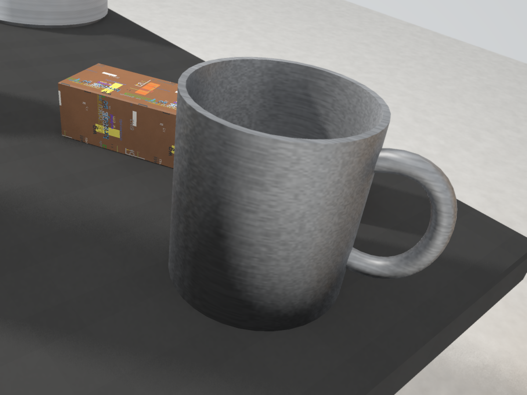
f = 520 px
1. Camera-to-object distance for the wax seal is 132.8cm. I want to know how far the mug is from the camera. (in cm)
18.1
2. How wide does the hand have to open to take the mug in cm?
11.3
